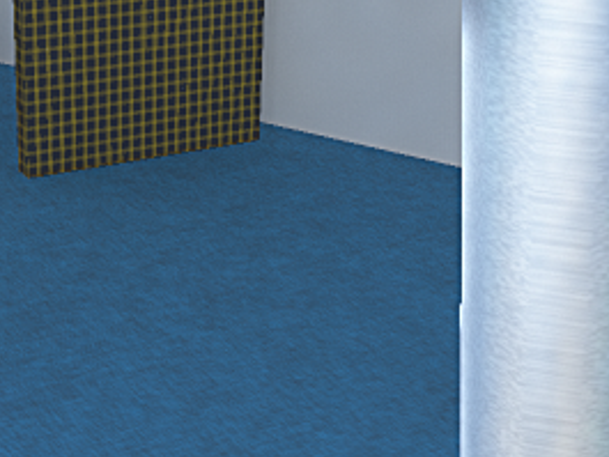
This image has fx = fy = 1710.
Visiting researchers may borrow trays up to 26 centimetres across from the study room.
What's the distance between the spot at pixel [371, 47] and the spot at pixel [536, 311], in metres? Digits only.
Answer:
3.064
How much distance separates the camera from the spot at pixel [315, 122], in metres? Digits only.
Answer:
3.574
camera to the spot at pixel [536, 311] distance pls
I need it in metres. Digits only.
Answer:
0.416
